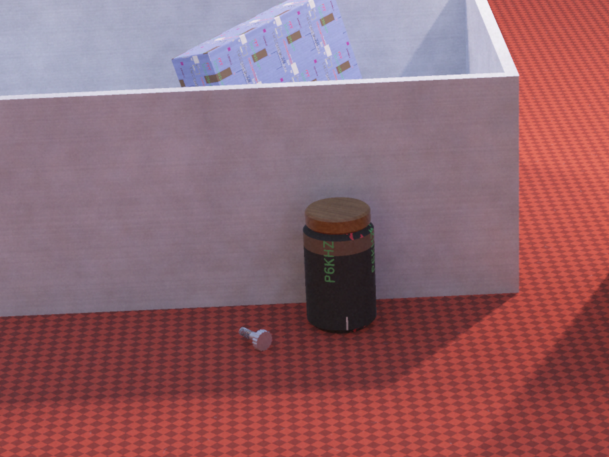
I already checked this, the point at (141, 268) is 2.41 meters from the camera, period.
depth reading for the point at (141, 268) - 2.41 meters.
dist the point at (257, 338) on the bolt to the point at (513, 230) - 0.37 meters.
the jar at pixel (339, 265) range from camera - 2.29 meters.
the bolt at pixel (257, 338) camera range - 2.29 meters.
